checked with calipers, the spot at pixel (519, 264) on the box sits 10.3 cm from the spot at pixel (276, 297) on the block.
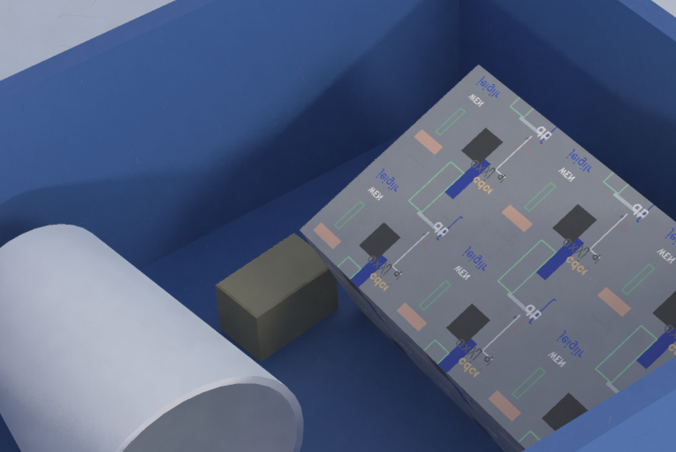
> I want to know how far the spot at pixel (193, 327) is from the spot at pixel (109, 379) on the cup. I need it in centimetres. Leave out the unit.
3.7
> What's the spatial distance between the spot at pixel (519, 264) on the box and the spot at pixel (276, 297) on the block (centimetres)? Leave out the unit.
10.3
